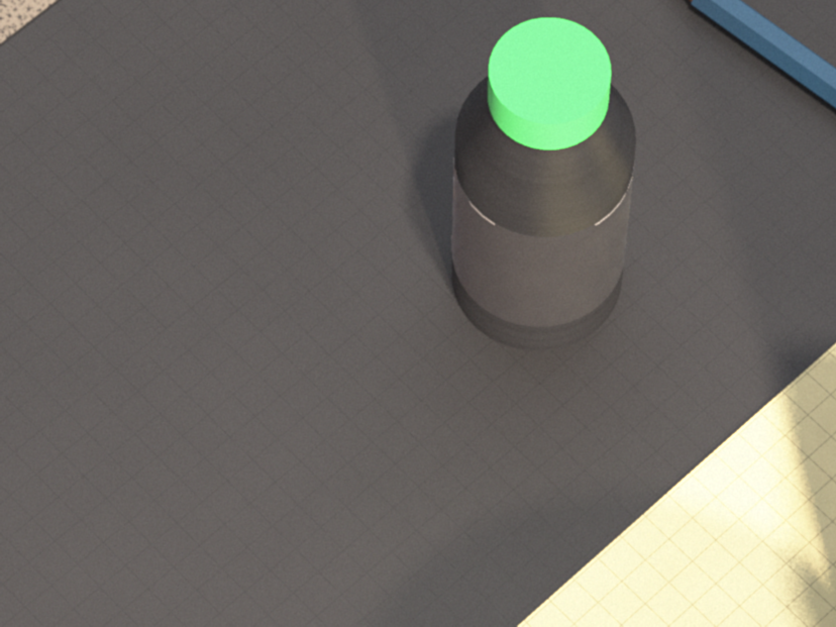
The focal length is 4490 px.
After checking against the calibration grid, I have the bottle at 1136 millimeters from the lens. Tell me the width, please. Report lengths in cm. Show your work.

Depth ≈ 113.6 cm (from the question)
Endpoints: (453, 179), (632, 190)
Apparent span = √((632 - 453)² + (190 - 179)²) = 179 px
Real span = depth × apparent span / focal length = 113.6 × 179 / 4490 = 4.5 cm
